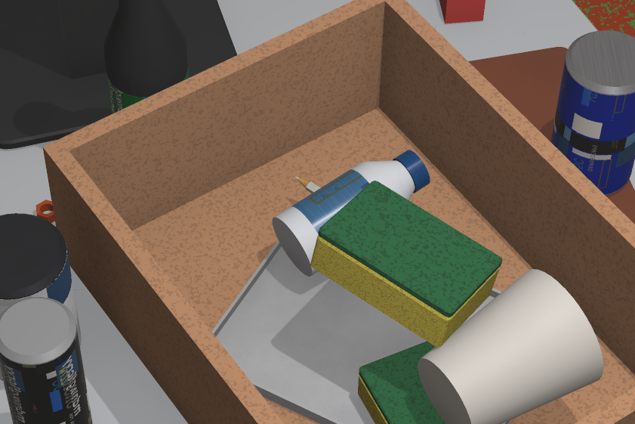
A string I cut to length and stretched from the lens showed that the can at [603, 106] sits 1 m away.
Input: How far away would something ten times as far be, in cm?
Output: 1000 cm
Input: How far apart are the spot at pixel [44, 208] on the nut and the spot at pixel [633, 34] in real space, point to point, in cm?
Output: 96.8 cm
